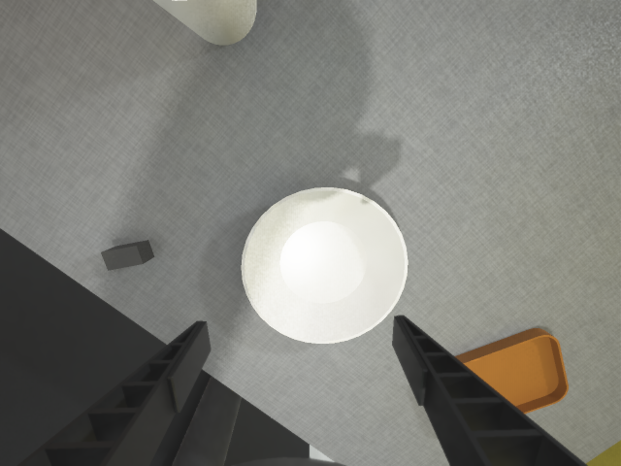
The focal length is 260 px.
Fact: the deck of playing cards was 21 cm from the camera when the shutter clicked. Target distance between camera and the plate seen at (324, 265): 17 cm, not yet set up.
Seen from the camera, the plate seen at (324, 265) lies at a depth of 27.1 cm.
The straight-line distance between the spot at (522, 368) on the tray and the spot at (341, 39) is 40.2 cm.
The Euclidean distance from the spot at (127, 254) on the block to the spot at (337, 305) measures 20.9 cm.
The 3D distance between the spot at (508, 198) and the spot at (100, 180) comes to 39.5 cm.
